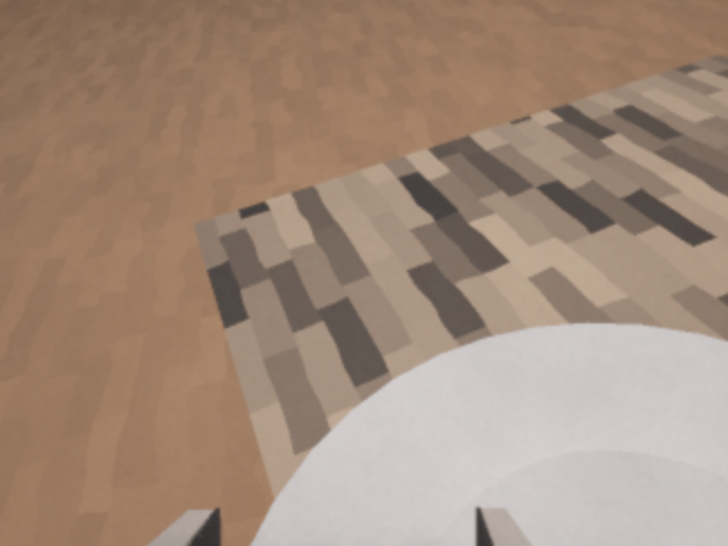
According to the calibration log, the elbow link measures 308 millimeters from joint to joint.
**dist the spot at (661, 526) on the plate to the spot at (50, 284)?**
approximately 295 millimeters

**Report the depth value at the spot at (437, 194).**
approximately 321 millimeters

